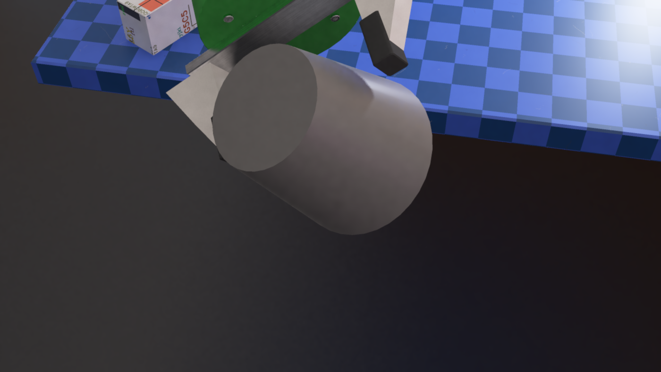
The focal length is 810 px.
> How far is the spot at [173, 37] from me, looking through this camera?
roughly 0.777 m
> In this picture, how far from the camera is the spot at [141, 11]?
roughly 0.74 m
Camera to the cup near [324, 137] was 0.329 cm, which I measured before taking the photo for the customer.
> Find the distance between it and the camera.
0.329 cm can't be right. It looks like about 0.329 m.
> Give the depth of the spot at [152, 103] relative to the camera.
roughly 2.035 m
